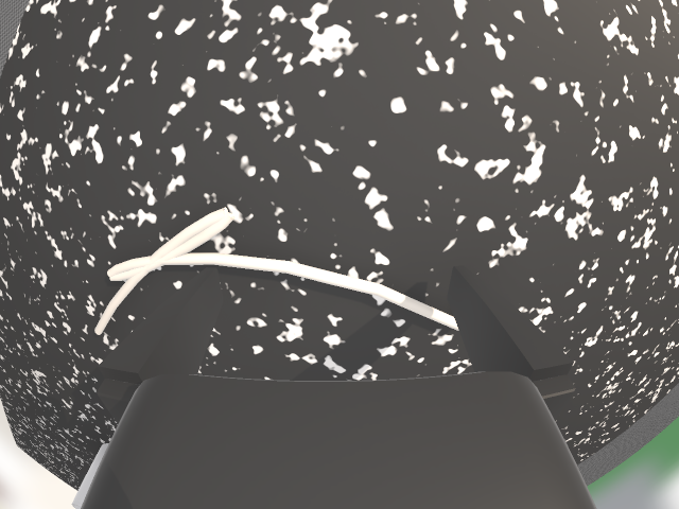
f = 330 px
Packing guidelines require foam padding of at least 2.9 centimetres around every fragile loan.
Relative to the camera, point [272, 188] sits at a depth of 12.2 centimetres.
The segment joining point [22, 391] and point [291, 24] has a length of 42.9 centimetres.
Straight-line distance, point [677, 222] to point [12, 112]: 38.1 centimetres.
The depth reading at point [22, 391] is 22 centimetres.
